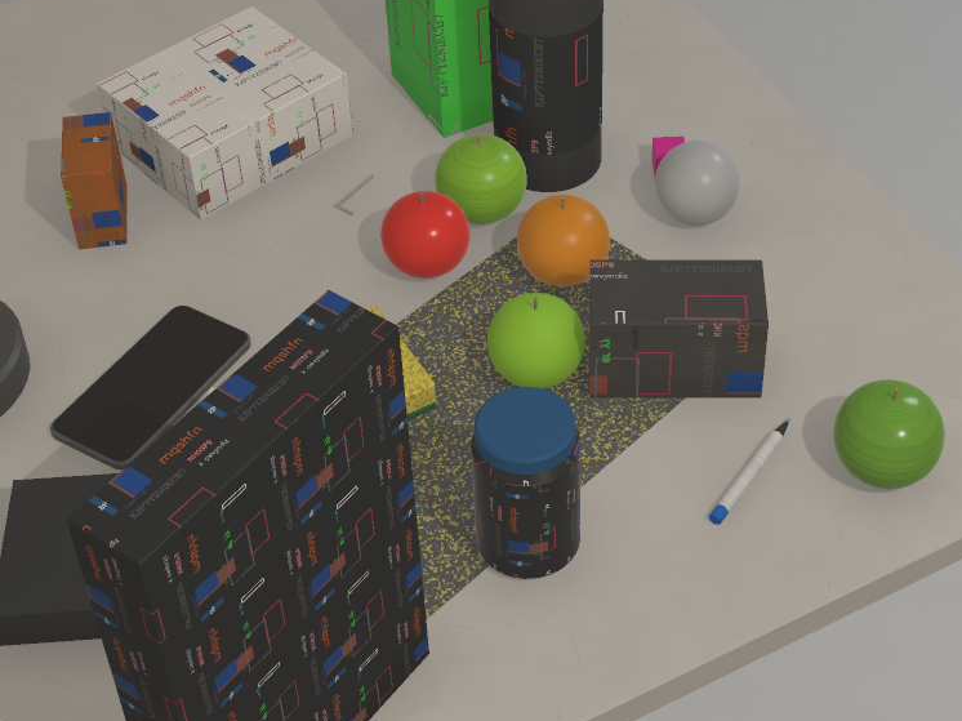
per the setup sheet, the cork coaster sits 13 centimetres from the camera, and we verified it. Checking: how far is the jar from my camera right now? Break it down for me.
Physical span: about 6.7 cm
Edge pixels: (473, 483), (579, 483)
Span in pixels = 579 - 473 = 106 px
Focal length: about 1900 px
Distance = focal length * physical span / span in pixels = 1900 * 6.7 / 106 = 120.1 cm
